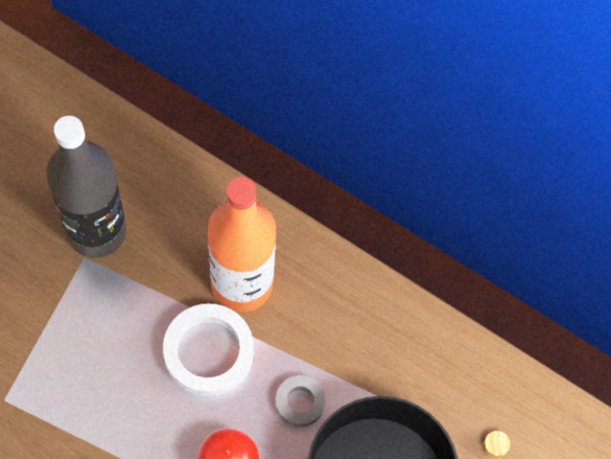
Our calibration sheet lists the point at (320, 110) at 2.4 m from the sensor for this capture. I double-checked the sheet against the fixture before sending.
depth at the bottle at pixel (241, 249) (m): 1.56
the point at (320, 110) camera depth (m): 2.4
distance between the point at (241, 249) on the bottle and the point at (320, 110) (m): 0.88
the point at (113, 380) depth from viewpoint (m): 1.71
